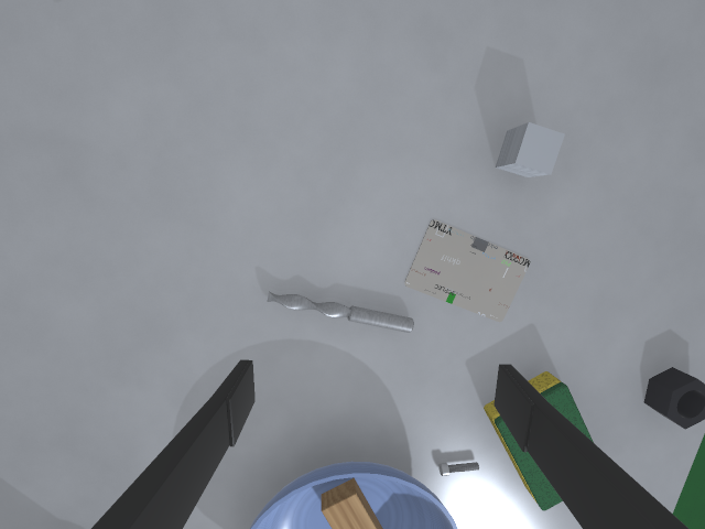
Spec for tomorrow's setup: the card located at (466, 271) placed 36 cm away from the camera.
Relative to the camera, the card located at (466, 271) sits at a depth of 26 cm.
